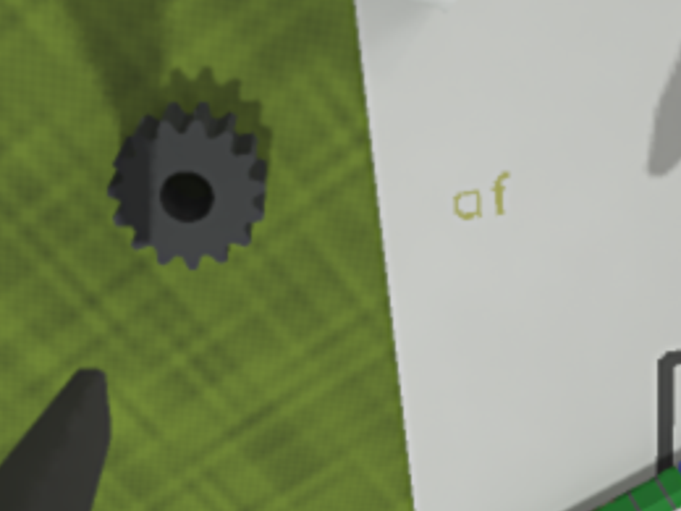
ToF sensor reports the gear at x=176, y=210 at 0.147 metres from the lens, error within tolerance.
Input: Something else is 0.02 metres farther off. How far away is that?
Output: 0.167 metres.
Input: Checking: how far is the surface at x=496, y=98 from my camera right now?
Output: Roughly 0.151 metres.
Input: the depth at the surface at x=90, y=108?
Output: Roughly 0.148 metres.
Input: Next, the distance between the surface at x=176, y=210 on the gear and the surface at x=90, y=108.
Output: Roughly 0.021 metres.
